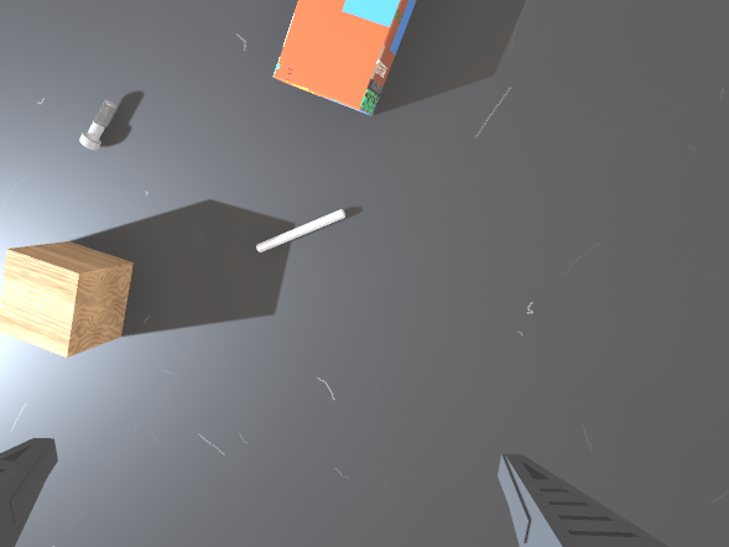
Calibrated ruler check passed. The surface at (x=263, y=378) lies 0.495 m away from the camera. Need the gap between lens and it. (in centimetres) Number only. 49.5
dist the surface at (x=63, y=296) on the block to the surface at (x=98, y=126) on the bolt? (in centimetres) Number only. 14.5
